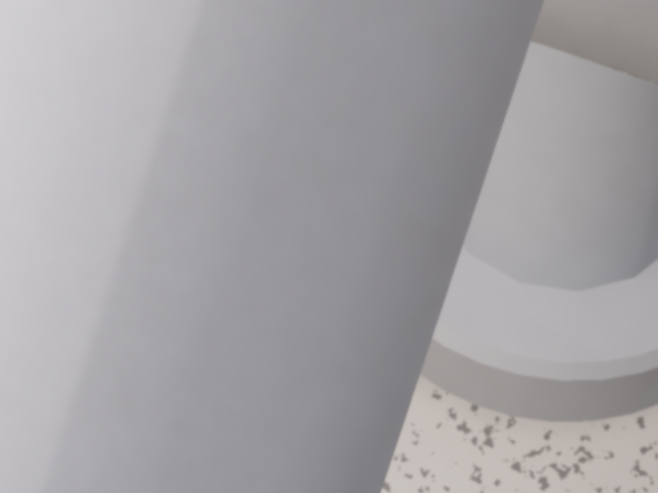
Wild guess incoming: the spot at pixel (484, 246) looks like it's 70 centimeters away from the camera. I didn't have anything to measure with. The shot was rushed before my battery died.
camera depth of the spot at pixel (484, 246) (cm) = 55.1
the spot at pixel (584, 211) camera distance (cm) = 51.6
